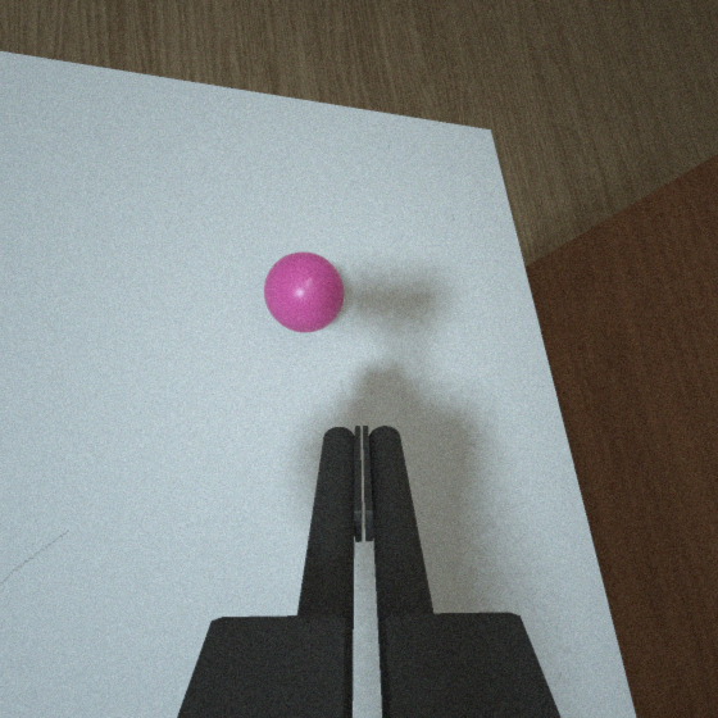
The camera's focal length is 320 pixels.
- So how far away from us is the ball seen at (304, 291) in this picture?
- 15.4 cm.
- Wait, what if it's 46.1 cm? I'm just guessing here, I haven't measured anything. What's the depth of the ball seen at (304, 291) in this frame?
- 15.4 cm.
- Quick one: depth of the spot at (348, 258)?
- 21.2 cm.
